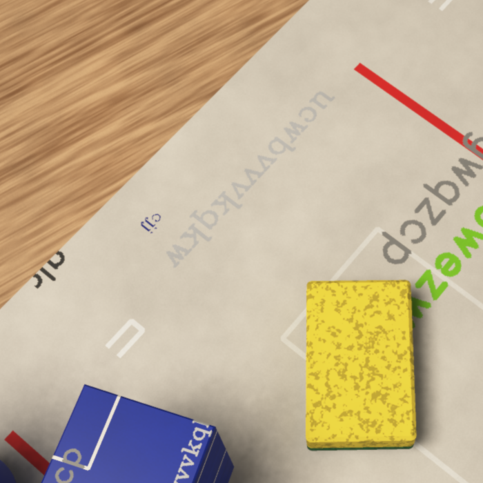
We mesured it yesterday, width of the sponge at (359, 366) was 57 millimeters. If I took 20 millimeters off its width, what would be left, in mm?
37 millimeters
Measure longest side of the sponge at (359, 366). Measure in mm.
approximately 91 millimeters
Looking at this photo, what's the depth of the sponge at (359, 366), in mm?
approximately 580 millimeters
